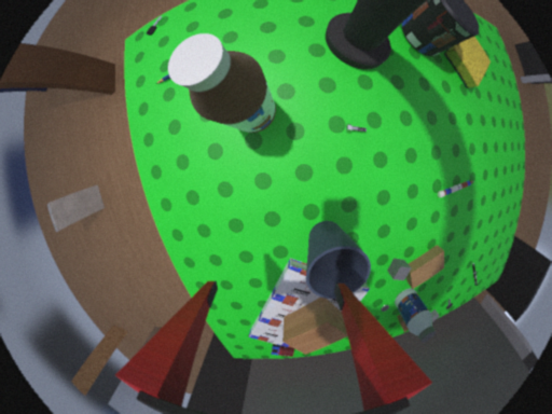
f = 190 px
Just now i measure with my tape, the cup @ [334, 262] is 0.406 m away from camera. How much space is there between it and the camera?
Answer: 0.406 m
